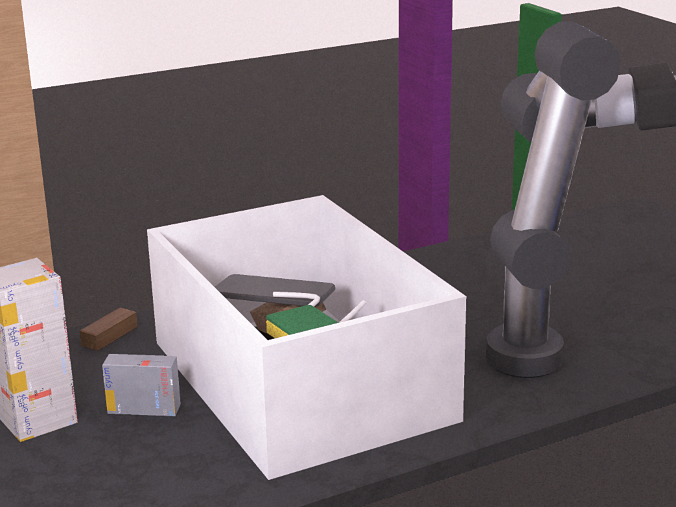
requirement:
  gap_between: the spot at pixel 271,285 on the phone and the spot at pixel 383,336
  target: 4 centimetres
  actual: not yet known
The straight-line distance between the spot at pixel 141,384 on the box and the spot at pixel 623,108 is 69 centimetres.
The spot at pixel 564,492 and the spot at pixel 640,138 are 269 centimetres apart.
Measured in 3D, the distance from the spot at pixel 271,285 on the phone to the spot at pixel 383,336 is 29 centimetres.
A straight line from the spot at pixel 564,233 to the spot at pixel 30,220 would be 128 centimetres long.
